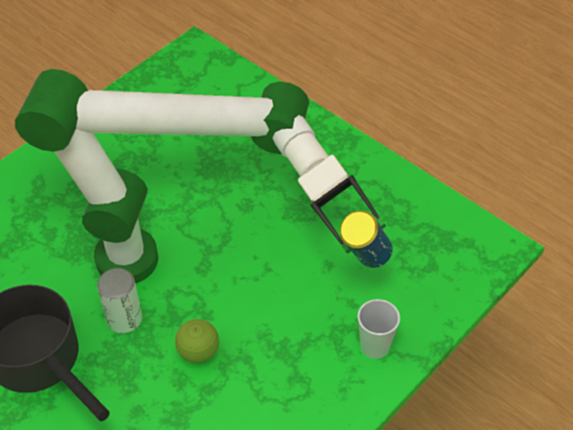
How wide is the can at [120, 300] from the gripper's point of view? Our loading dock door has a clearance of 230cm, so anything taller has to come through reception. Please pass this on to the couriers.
6cm

